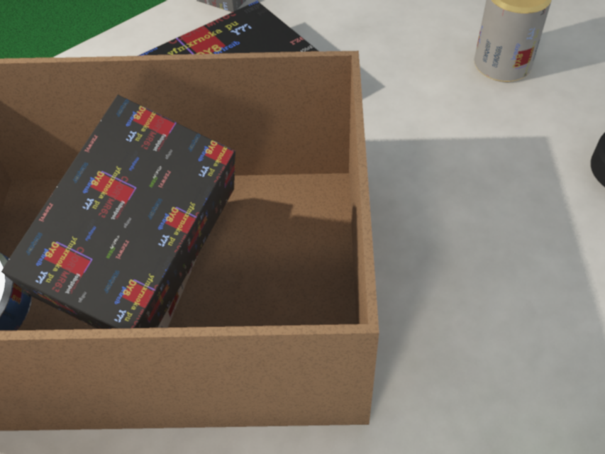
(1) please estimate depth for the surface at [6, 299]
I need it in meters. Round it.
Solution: 0.53 m.
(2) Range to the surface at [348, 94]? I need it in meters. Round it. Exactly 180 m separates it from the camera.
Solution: 180 m can't be right. It looks like about 0.68 m.
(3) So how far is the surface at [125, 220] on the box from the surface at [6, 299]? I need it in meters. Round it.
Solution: 0.12 m.
